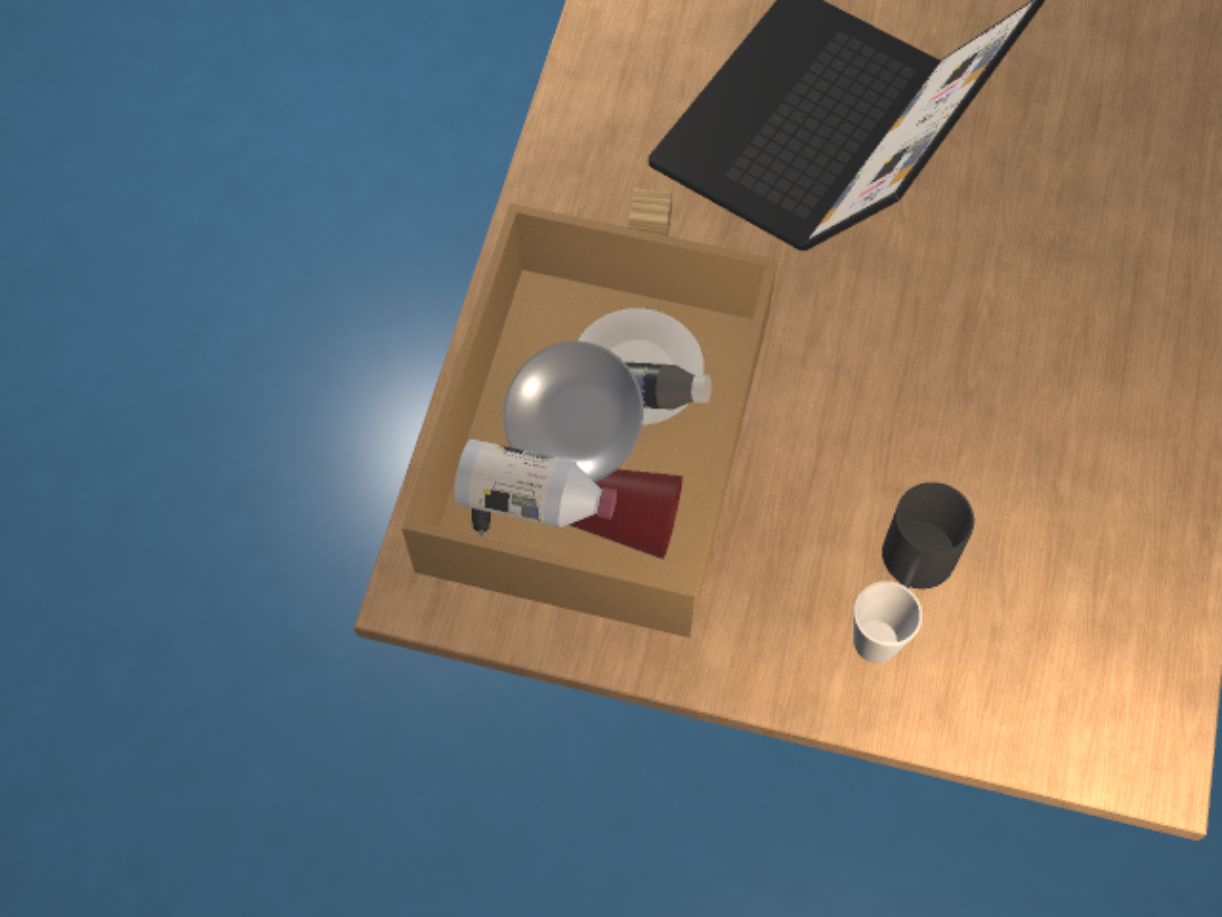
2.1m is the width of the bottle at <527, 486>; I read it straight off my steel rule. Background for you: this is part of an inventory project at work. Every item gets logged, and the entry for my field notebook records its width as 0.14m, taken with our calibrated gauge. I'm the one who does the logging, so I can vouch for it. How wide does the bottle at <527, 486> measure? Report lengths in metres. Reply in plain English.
That 2.1m doesn't fit this picture. I'd estimate 0.07m.

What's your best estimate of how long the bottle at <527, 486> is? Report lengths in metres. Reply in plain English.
It measures roughly 0.16m.

